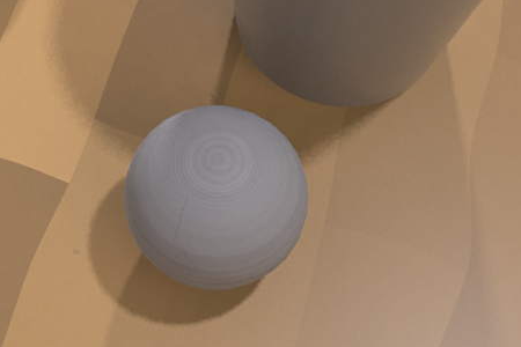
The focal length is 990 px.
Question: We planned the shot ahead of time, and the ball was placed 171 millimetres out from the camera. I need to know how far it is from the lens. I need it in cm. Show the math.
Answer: Distance = 17.1 cm (your figure)
No estimate is needed, so the answer is 17.1 cm.
